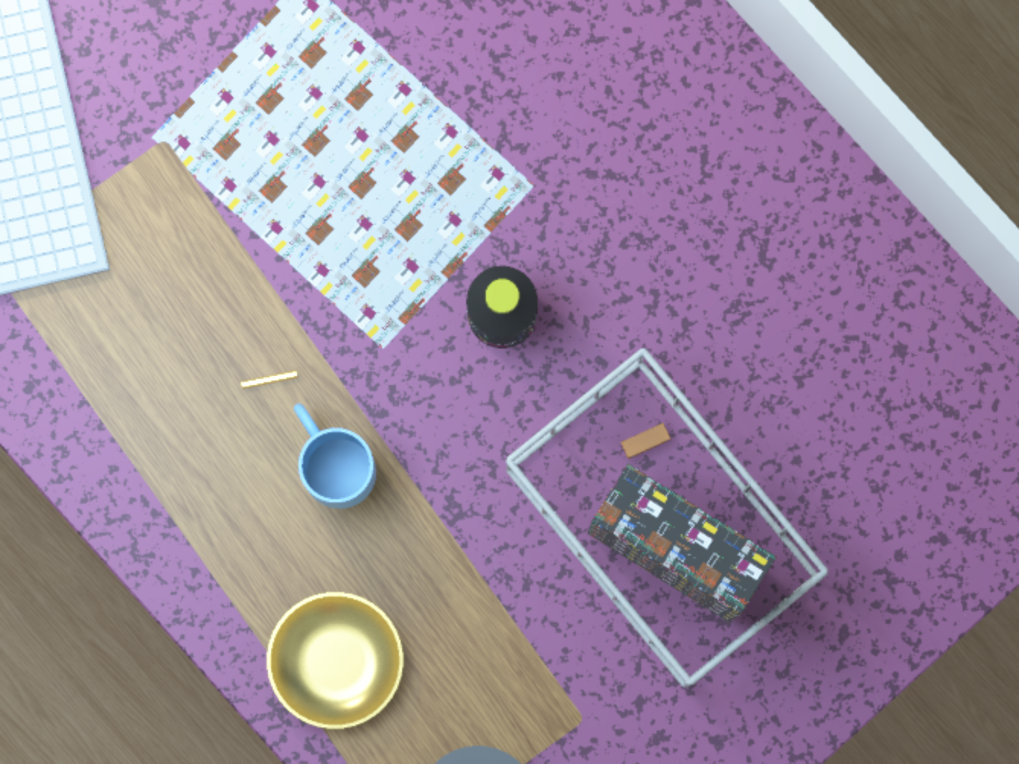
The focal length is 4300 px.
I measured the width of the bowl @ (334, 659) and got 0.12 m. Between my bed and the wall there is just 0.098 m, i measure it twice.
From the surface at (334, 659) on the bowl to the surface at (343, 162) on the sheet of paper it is 0.45 m.
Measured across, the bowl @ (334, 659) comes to 0.12 m.
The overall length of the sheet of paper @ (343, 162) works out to 0.29 m.
